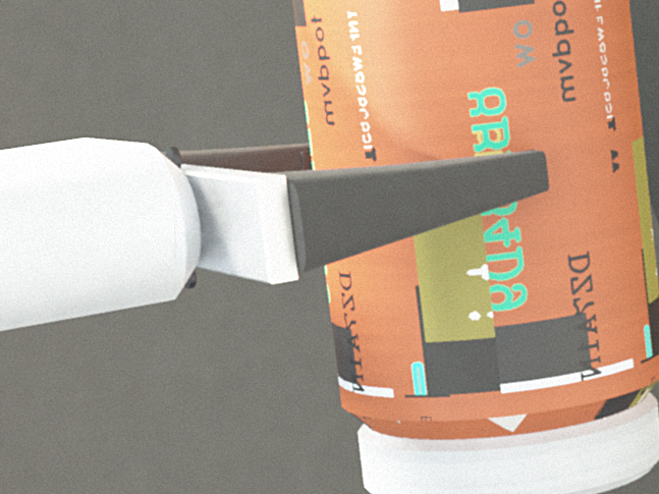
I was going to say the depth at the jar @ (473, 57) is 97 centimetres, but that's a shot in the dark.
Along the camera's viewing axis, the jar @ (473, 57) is 49.3 centimetres out.
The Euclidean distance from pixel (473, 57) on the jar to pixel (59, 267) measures 9.4 centimetres.
